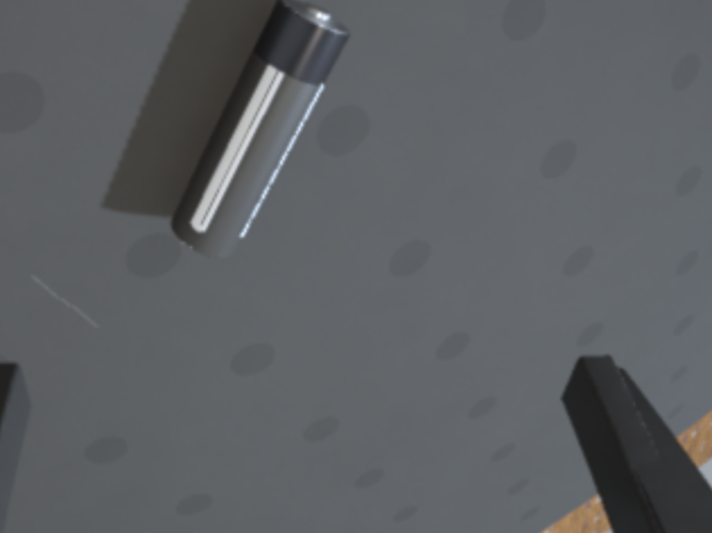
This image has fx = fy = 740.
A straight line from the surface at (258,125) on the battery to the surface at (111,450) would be 4.3 in long.
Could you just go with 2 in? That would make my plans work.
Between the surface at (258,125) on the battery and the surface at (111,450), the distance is 4.3 in.
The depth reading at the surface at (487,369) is 9.8 in.
